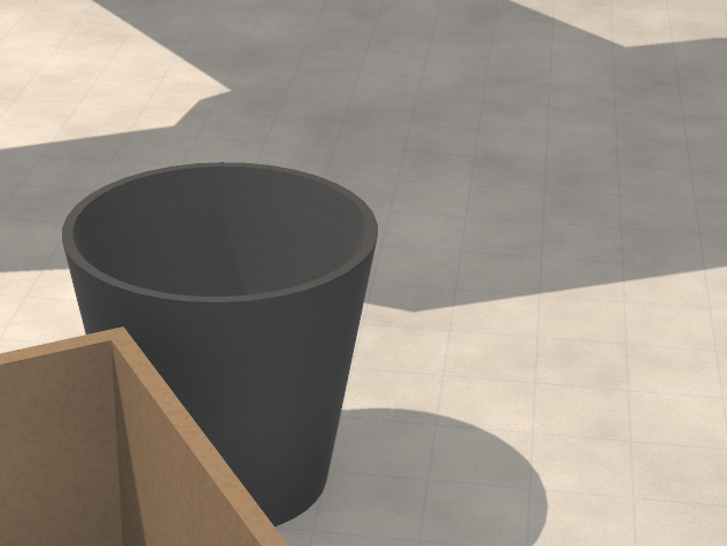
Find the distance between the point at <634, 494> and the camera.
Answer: 19.6in
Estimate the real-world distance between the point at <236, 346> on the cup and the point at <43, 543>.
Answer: 2.9in
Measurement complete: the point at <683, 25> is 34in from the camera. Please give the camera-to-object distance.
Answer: 34in
